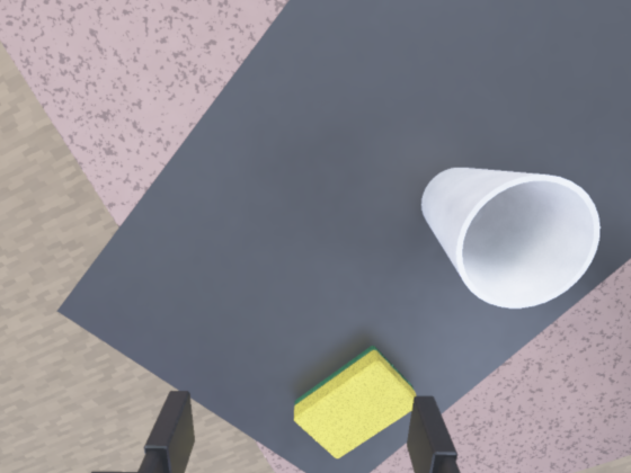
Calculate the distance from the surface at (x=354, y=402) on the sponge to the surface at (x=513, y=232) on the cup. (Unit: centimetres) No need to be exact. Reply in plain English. The 3D distance between the surface at (x=354, y=402) on the sponge and the surface at (x=513, y=232) on the cup comes to 20 cm.
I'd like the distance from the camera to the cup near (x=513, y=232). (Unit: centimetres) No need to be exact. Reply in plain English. The depth of the cup near (x=513, y=232) is 28 cm.
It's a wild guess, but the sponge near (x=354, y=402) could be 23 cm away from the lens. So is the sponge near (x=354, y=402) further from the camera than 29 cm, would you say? Yes.
